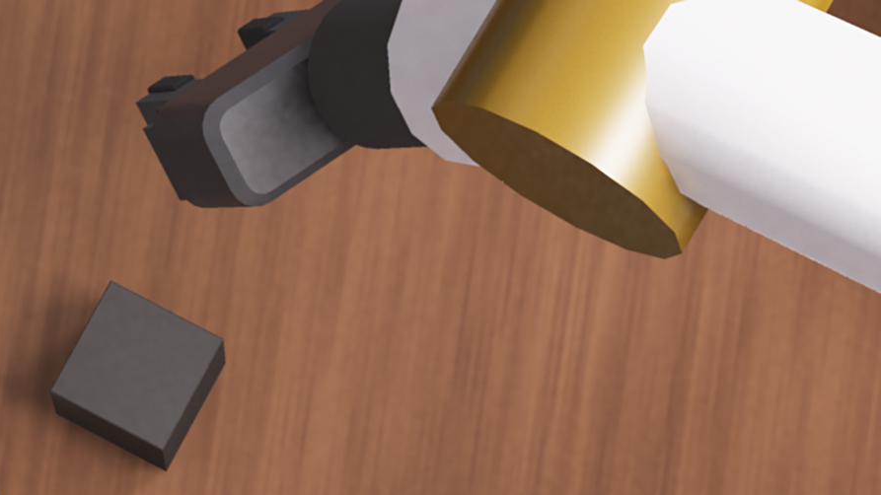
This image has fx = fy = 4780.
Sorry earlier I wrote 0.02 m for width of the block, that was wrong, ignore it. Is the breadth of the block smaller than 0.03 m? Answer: no
